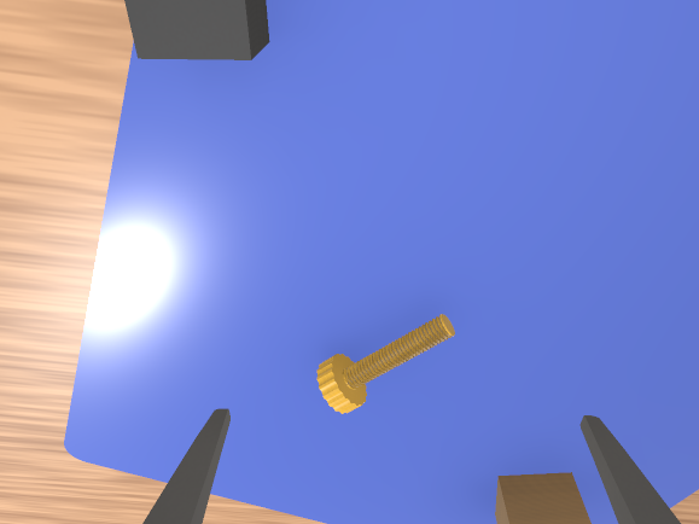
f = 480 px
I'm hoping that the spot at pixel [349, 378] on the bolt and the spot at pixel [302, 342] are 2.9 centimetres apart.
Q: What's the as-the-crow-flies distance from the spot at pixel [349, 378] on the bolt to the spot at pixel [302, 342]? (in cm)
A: around 2.1 centimetres
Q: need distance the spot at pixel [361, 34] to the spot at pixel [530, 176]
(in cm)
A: around 5.9 centimetres
